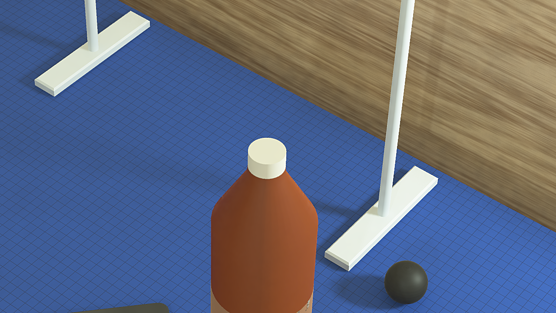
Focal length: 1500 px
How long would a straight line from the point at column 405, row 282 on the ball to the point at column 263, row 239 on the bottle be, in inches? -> Roughly 11.4 inches.
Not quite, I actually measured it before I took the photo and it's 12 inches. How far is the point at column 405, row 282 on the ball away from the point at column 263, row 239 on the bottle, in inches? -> 12 inches.
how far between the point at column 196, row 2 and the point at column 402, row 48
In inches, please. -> Roughly 21.7 inches.
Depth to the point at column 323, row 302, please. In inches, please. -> Roughly 60.9 inches.
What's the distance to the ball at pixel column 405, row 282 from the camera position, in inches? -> Roughly 59.7 inches.
